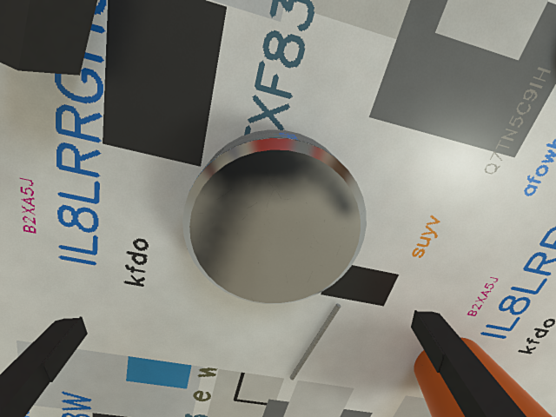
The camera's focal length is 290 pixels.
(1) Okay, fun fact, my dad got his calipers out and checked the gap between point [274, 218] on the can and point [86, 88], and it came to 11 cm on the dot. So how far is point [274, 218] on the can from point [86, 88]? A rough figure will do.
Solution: It's 11 cm.
